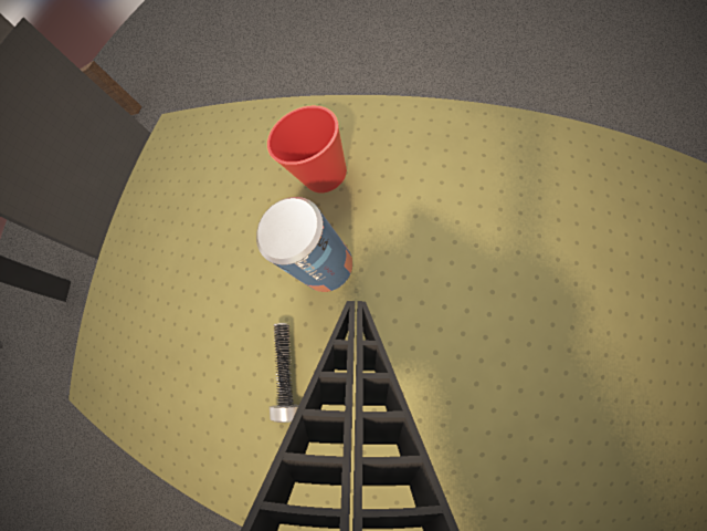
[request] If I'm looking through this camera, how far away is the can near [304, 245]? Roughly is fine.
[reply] about 0.28 m
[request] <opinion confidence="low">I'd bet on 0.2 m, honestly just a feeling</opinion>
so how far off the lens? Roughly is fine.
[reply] about 0.28 m
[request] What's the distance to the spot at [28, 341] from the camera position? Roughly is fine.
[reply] about 1.55 m
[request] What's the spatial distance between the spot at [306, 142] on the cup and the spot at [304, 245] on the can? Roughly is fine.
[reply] about 0.2 m
